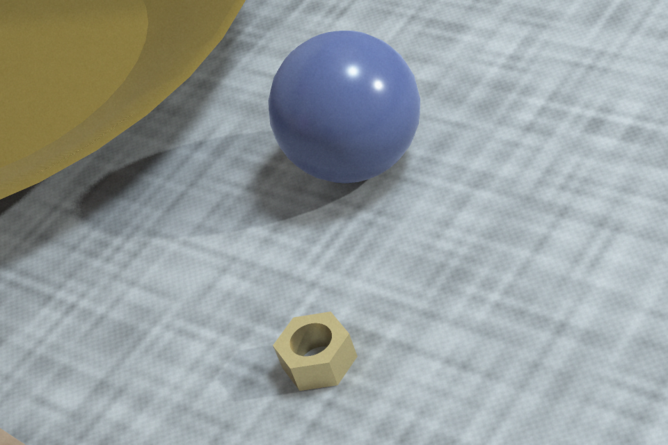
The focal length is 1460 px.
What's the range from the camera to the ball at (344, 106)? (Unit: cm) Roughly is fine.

around 36 cm

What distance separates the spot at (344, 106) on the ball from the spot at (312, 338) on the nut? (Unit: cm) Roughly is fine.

around 6 cm

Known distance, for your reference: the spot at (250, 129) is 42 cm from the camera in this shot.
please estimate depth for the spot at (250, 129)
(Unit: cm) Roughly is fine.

42 cm

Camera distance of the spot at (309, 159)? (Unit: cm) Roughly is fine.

around 37 cm

